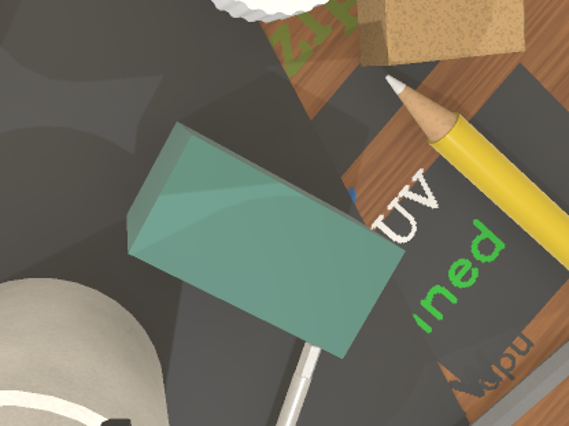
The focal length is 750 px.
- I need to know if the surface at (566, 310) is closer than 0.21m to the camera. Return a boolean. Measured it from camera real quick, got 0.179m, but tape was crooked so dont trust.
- False.
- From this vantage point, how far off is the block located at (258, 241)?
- Approximately 0.172m.
